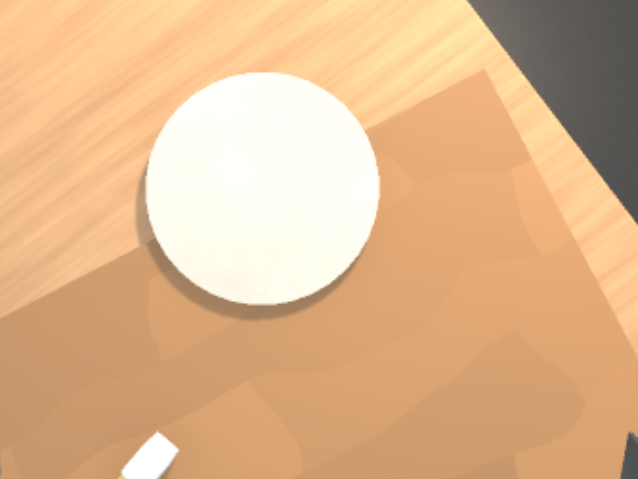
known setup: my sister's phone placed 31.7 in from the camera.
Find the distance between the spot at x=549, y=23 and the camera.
About 48.8 in
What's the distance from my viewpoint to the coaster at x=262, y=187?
About 16.7 in
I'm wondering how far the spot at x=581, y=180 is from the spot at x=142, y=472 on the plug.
About 8.8 in
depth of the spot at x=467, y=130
About 17 in
